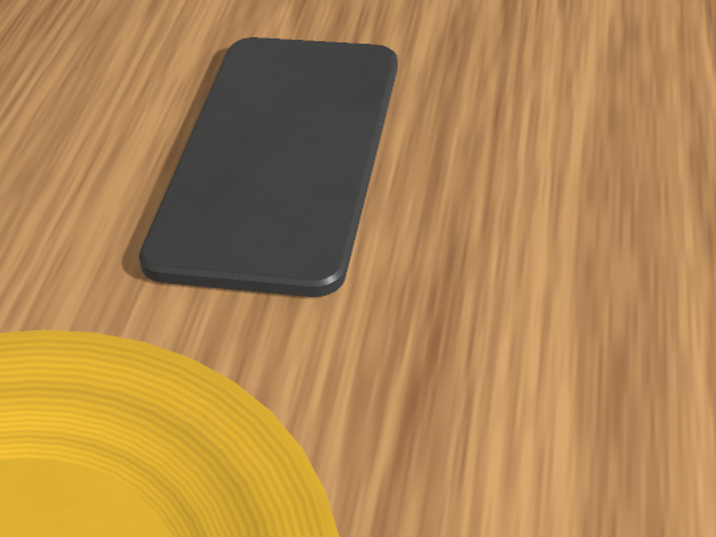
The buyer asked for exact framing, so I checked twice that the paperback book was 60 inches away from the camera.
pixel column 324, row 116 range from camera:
20.4 inches.
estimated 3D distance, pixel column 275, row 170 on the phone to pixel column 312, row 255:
2.1 inches.
